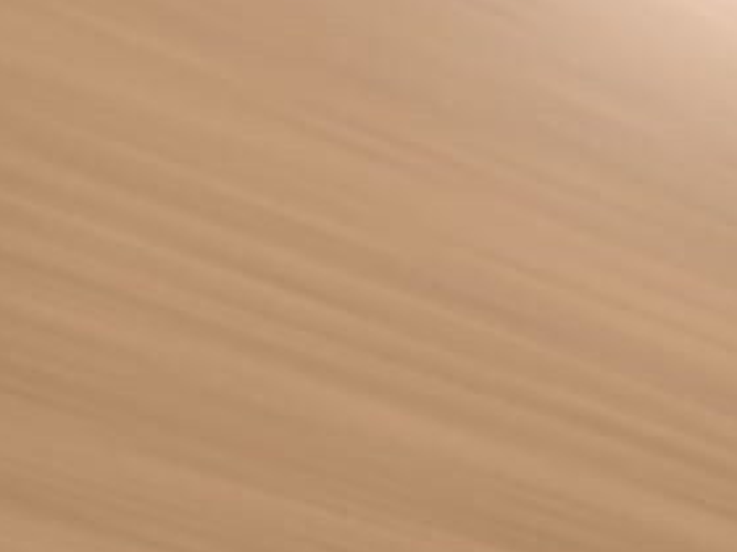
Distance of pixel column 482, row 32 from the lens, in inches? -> About 8.2 inches.
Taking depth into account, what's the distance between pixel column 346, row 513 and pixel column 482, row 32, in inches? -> Straight line: 3.3 inches.
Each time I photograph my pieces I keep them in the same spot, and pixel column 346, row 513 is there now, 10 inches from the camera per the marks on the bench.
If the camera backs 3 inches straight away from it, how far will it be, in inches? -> That would be 13 inches.
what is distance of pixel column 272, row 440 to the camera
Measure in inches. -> That's 9.7 inches.
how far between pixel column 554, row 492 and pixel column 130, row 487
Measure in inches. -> I get 2.6 inches.
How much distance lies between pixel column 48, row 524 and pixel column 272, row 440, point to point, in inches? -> I get 1.5 inches.
